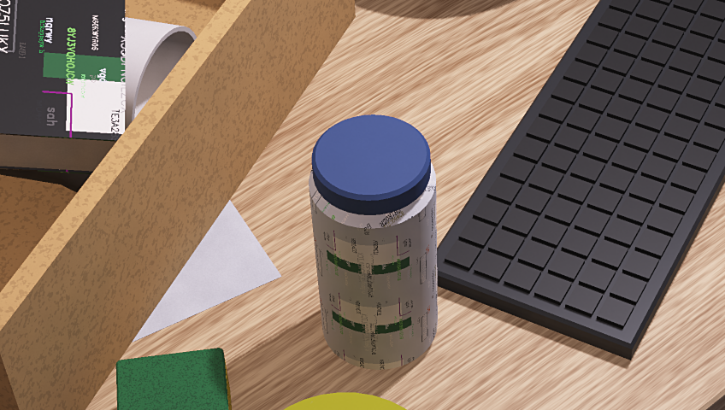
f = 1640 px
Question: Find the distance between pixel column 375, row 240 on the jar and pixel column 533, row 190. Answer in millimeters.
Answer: roughly 182 millimeters

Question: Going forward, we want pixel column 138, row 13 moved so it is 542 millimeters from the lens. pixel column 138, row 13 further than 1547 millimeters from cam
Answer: No

